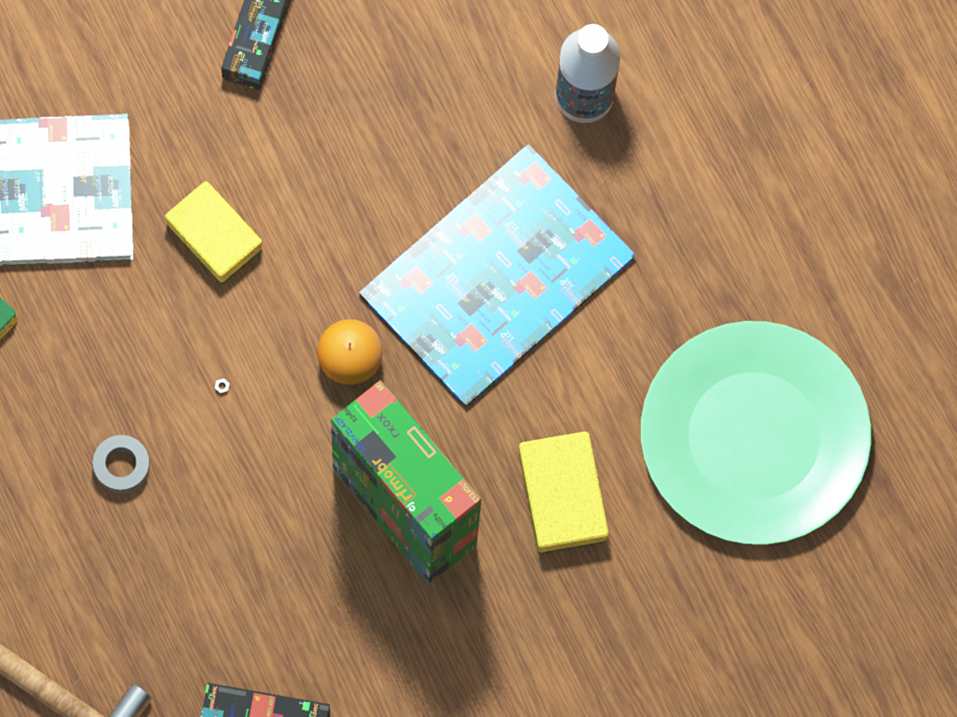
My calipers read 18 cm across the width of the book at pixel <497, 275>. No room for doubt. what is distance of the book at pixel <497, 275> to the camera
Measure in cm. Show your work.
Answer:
Physical span ≈ 18.0 cm (from the question)
Edges: (445, 217), (549, 333)
Span in pixels = sqrt((549 - 445)^2 + (333 - 217)^2) = 156 px
Focal length ≈ 4360 px
Distance = focal length * physical span / span in pixels = 4360 * 18.0 / 156 = 503.1 cm
